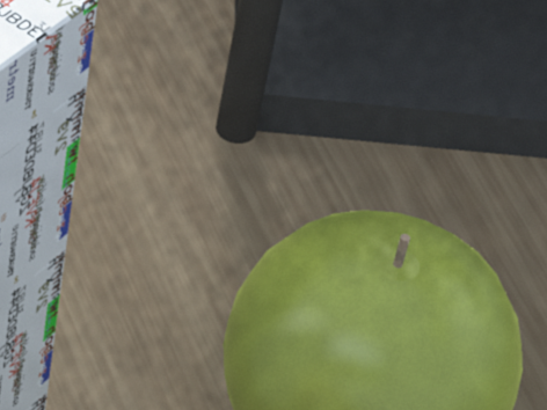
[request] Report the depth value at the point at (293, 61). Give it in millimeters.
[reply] 763 millimetres
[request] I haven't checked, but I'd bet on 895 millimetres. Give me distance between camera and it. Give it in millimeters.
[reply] 763 millimetres
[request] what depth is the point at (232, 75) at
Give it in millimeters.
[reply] 740 millimetres
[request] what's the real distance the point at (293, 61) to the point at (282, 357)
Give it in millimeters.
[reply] 164 millimetres
